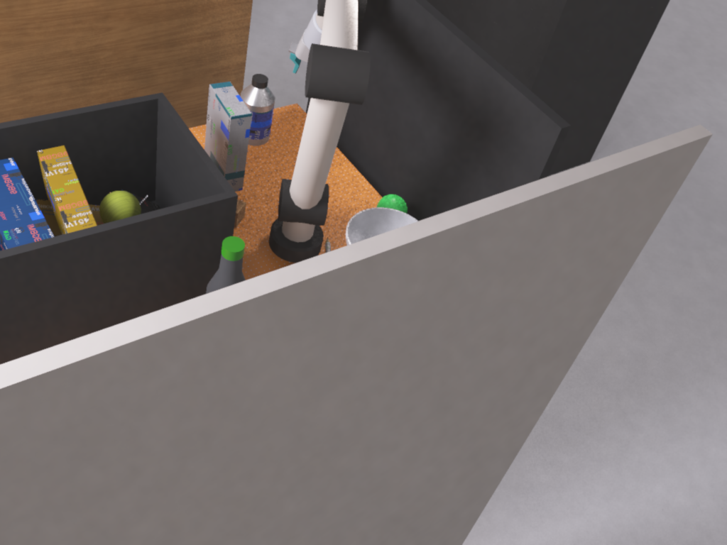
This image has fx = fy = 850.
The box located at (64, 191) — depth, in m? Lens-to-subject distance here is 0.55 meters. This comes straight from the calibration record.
The camera is 0.55 meters from the box located at (64, 191).
